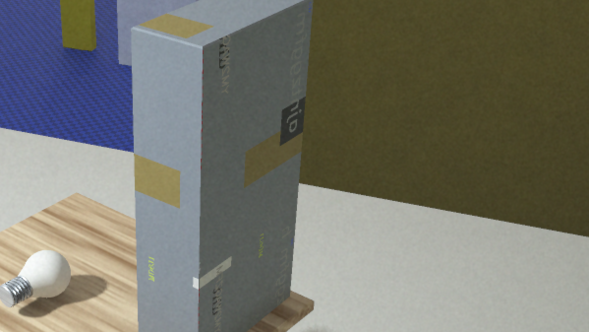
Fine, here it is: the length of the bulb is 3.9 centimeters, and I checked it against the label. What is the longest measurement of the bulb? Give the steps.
Actual span ≈ 3.9 cm (as stated)
There's nothing to calculate: the length is 3.9 cm.
